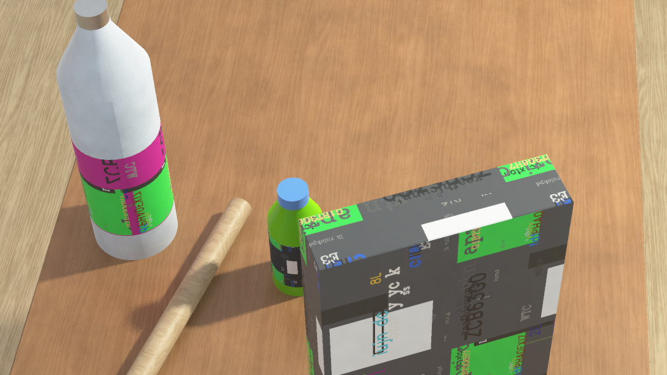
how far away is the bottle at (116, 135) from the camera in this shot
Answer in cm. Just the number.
132

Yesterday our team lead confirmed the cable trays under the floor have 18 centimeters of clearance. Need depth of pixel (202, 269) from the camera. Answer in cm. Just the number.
142

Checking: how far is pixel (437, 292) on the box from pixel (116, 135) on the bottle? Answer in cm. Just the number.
36

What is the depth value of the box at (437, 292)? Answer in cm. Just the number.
116

